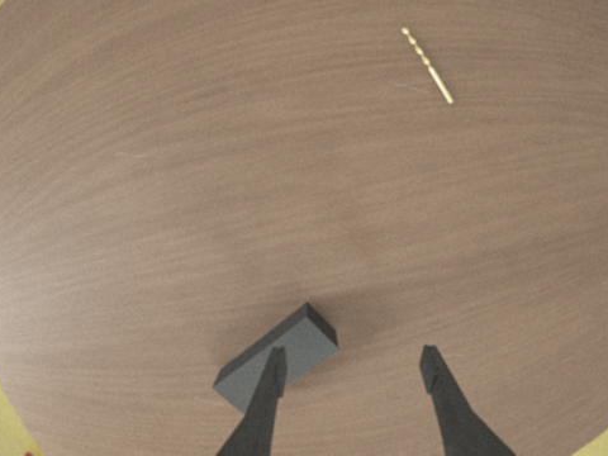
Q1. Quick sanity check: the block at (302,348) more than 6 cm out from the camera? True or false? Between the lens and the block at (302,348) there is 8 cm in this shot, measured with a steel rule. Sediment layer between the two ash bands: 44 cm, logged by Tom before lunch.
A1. True

